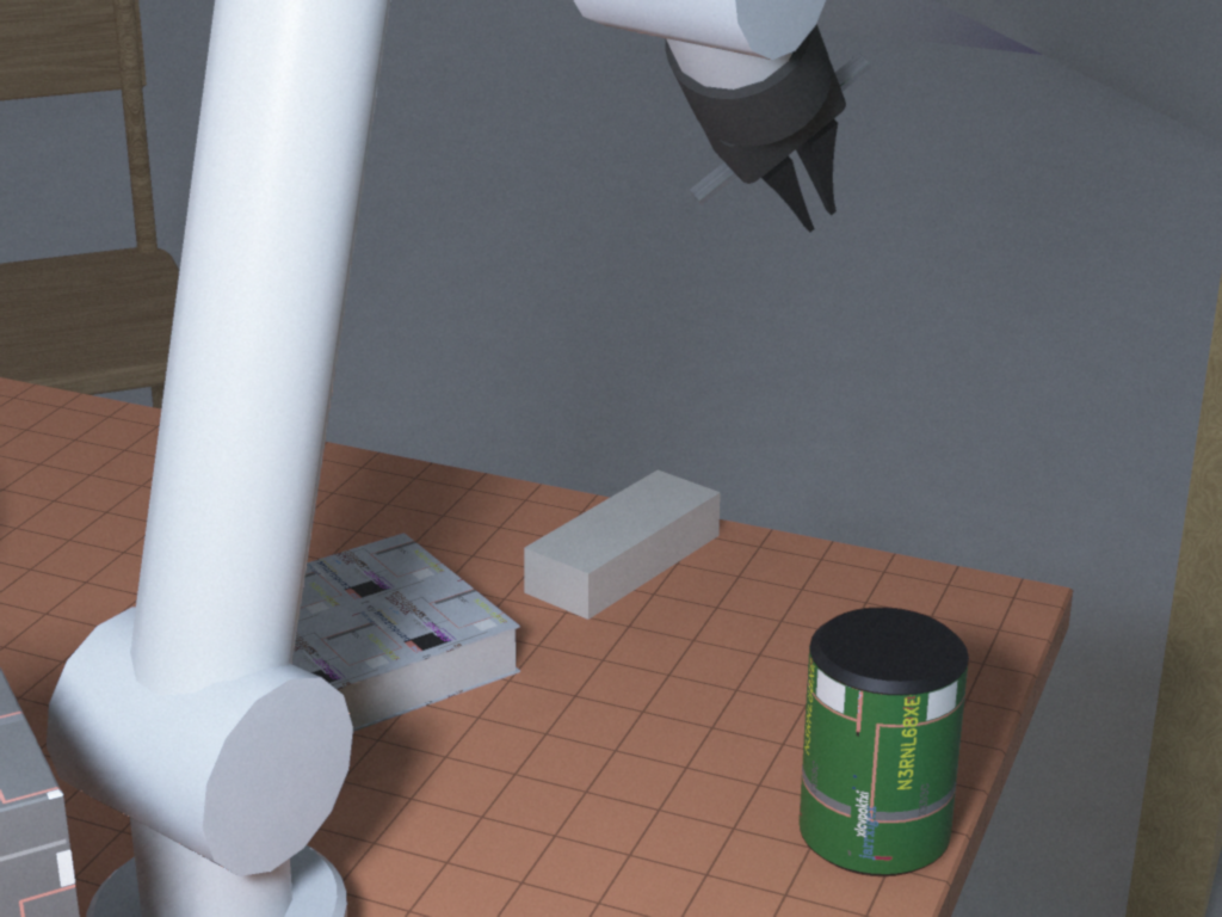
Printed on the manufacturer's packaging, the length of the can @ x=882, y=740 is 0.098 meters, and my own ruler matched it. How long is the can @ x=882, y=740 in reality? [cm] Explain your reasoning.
Actual size ≈ 9.8 cm (from the question)
There's nothing to calculate: the length is 9.8 cm.
